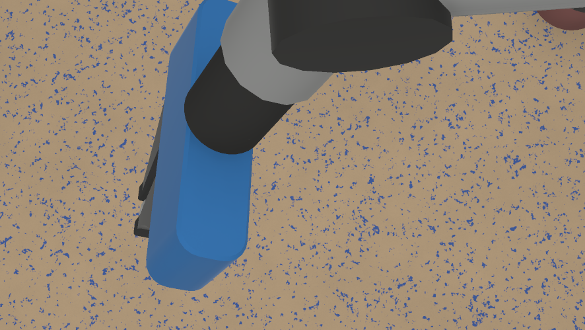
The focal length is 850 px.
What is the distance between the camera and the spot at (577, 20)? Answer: Approx. 0.655 m.
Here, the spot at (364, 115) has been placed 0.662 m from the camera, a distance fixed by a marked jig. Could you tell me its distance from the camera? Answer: 0.662 m.
